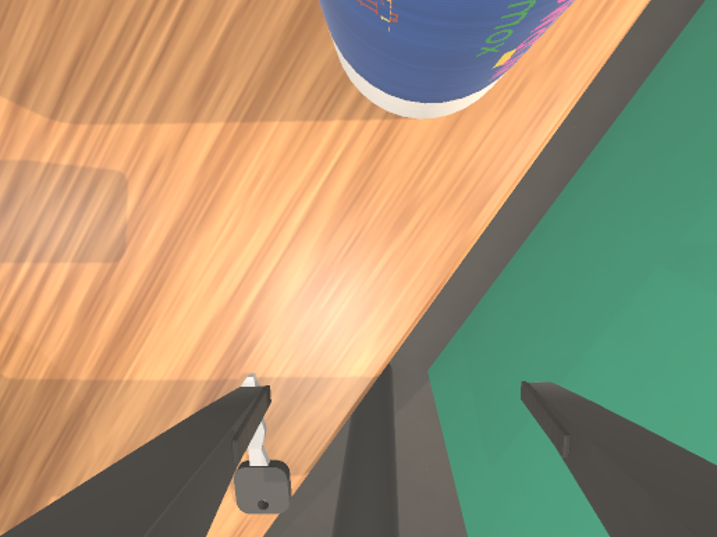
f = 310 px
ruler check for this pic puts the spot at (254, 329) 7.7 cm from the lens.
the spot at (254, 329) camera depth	7.7 cm
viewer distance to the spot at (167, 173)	7 cm
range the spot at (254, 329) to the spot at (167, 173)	4 cm
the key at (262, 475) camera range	8.3 cm
